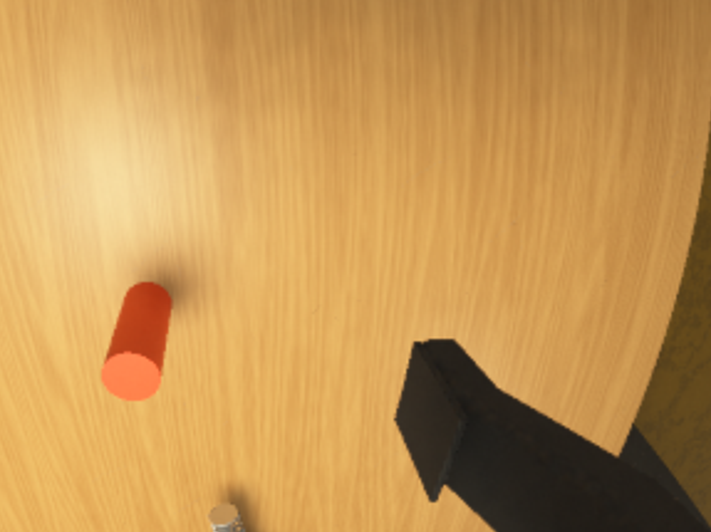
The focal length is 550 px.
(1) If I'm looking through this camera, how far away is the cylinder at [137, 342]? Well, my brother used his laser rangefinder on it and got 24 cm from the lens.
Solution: 24 cm.
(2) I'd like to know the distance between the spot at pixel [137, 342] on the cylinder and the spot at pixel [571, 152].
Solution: 27.1 cm.
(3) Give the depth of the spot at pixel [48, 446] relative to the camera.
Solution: 33 cm.
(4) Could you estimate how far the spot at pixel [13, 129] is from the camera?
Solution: 24.1 cm.
